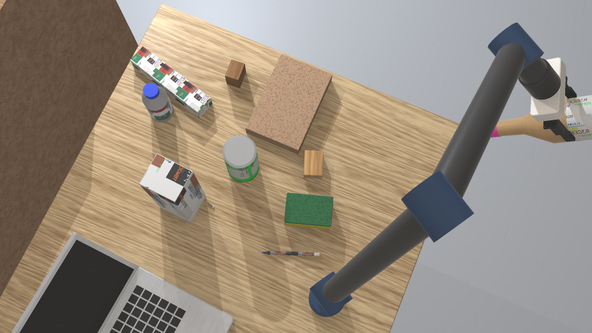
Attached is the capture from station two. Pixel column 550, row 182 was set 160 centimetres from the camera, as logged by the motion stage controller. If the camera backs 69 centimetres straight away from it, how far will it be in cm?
That would be 229 centimetres.
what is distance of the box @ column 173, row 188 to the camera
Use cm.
The depth is 82 centimetres.
